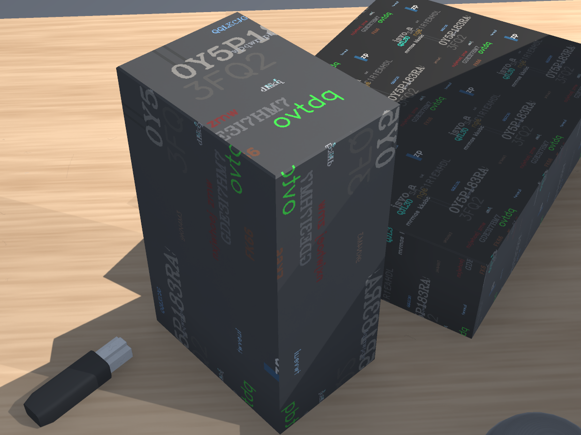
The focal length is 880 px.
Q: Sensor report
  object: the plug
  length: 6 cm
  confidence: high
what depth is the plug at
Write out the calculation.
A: Real size = 6.0 cm (as stated)
Opposite edges: (30, 417), (127, 344)
Size in the image = √((127 - 30)² + (417 - 344)²) = 121 px
Distance = focal length · real size / size in the image = 880 · 6.0 / 121 = 43.6 cm
